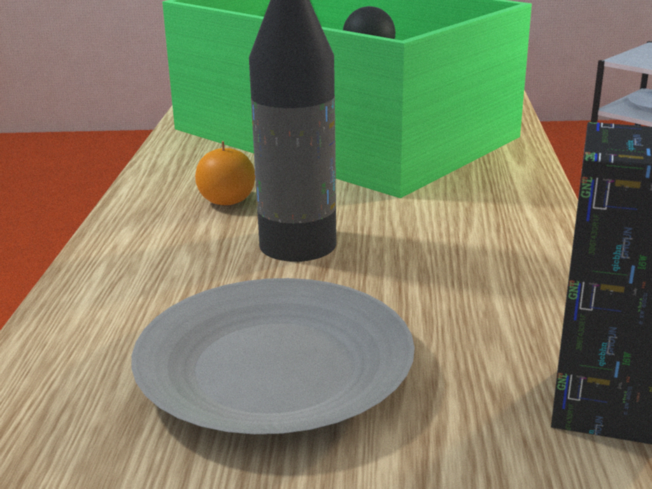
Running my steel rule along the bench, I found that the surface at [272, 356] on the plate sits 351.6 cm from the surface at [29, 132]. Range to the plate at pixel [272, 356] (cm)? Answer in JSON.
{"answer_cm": 66.8}

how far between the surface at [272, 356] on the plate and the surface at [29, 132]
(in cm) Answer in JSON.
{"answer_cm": 351.6}

